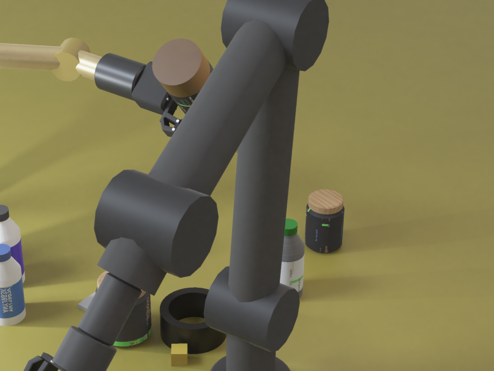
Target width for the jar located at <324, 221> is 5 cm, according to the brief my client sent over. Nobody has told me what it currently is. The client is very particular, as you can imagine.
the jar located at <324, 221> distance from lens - 197 cm
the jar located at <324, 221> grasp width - 6 cm
